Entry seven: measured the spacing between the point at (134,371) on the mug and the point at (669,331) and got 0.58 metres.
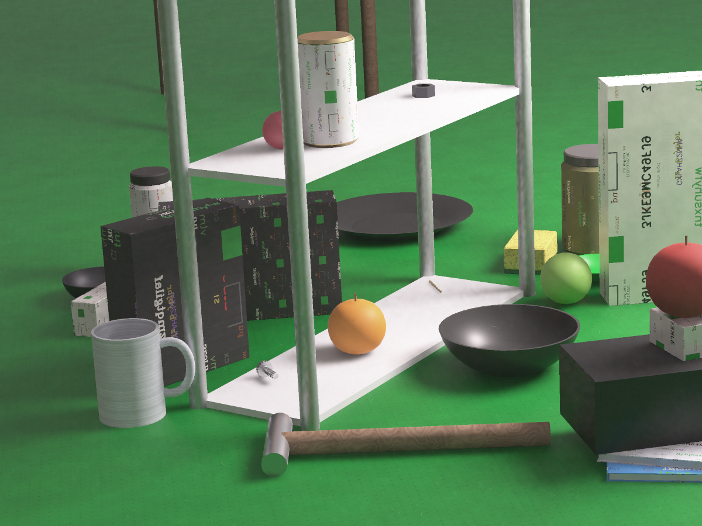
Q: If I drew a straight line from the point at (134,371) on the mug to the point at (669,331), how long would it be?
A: 0.58 metres
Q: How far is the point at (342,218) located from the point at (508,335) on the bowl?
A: Approximately 0.62 metres
